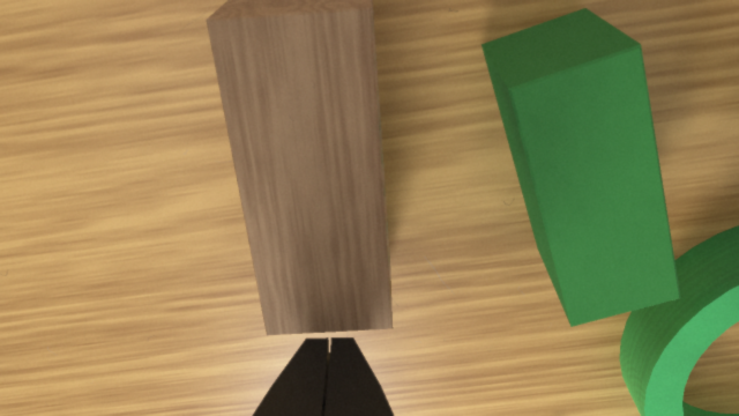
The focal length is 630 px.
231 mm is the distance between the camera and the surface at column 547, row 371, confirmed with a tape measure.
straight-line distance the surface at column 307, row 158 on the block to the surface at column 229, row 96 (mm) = 24
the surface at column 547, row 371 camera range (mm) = 231
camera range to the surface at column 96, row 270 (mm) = 212
